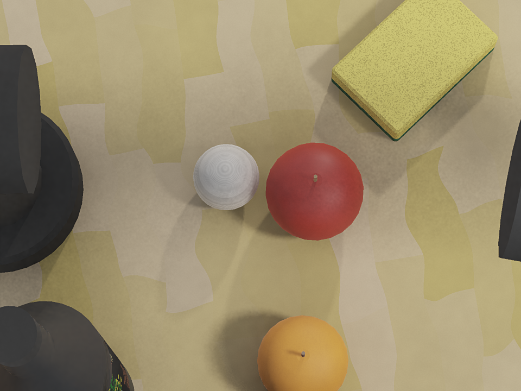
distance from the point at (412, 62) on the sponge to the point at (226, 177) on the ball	16.5 cm
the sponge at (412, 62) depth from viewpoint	114.3 cm
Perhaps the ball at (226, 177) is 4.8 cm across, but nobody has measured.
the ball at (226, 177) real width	4.7 cm
